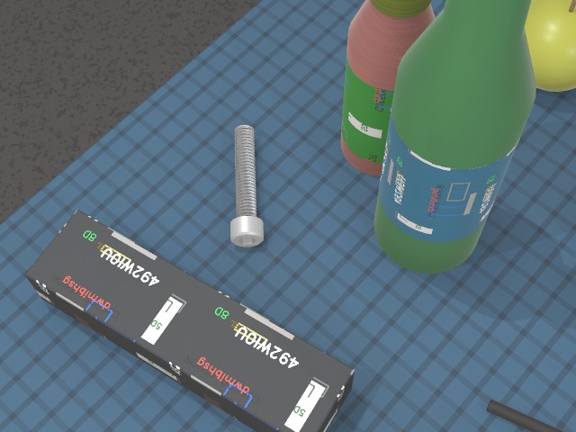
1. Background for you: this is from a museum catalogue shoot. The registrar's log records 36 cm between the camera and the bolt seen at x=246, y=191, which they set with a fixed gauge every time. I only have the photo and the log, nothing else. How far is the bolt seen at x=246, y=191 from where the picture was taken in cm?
36
